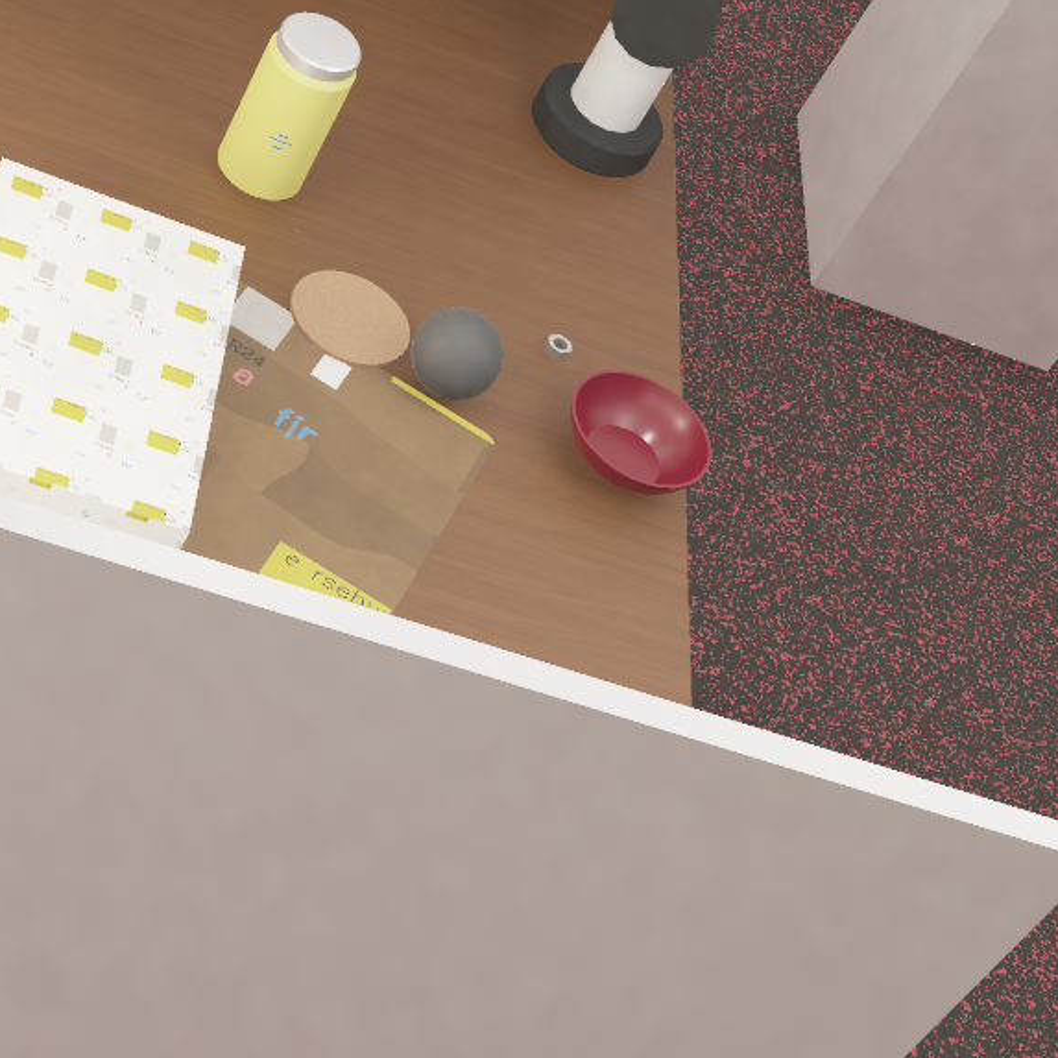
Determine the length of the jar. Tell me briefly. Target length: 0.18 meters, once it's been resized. The longest visible dimension of the jar is 0.15 meters.
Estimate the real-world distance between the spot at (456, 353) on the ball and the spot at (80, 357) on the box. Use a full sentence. Taking depth into account, the spot at (456, 353) on the ball and the spot at (80, 357) on the box are 0.31 meters apart.
